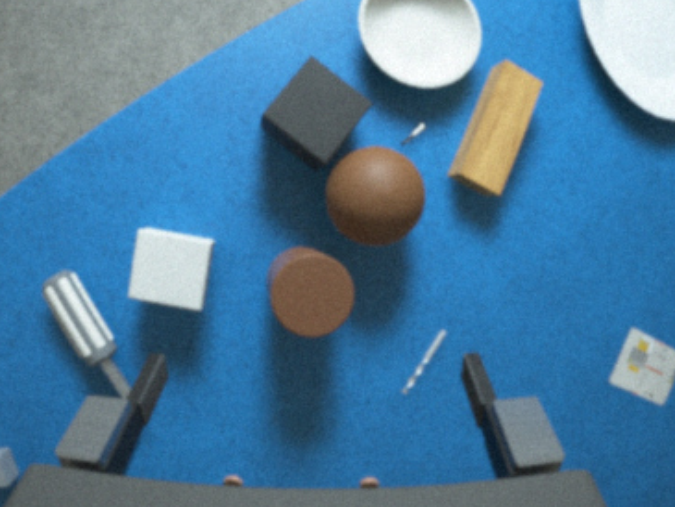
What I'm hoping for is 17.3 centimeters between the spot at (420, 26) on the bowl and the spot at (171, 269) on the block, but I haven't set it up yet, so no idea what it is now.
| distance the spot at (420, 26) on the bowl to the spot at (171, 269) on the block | 25.7 centimeters |
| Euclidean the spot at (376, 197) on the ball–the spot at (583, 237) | 21.2 centimeters |
